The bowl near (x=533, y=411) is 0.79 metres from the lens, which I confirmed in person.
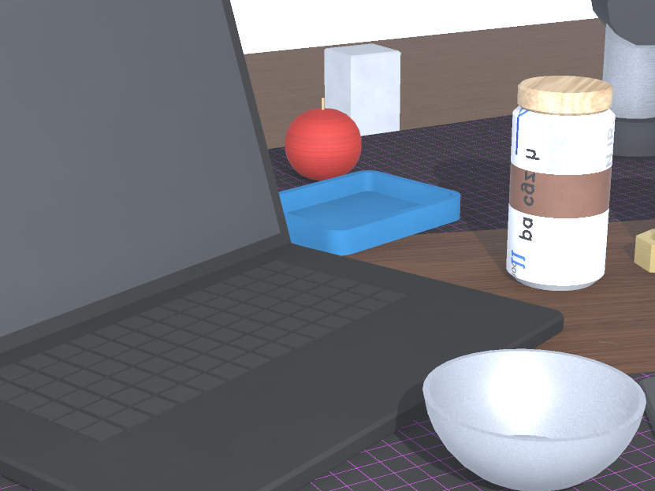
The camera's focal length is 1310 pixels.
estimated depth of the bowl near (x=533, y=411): 0.79 metres
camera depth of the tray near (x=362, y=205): 1.24 metres
